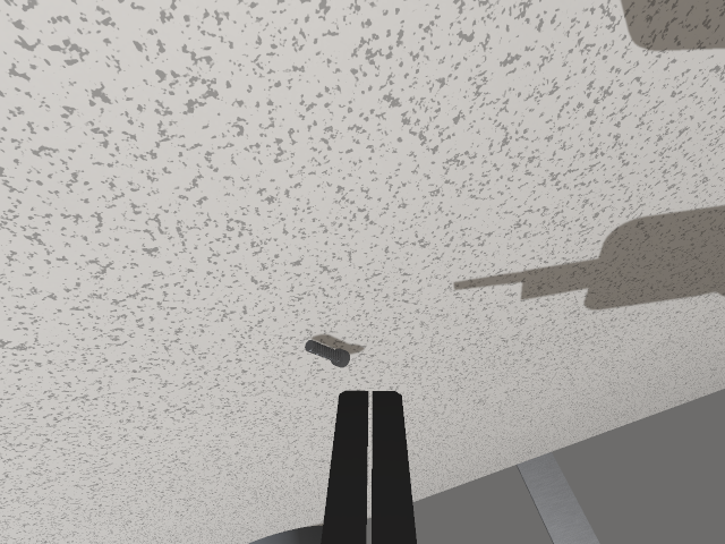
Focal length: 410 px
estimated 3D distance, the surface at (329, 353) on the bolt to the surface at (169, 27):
4 inches
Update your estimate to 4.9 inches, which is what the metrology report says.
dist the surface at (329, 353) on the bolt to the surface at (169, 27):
4.9 inches
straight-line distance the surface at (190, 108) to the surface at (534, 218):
4.5 inches
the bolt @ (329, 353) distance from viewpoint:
6.7 inches
